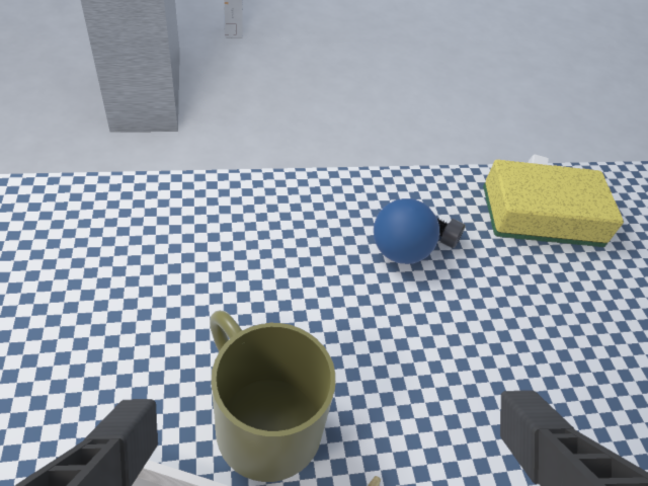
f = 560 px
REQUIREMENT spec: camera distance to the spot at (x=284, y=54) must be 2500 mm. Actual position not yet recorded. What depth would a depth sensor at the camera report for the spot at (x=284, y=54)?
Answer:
1904 mm
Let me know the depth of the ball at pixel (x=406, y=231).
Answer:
455 mm
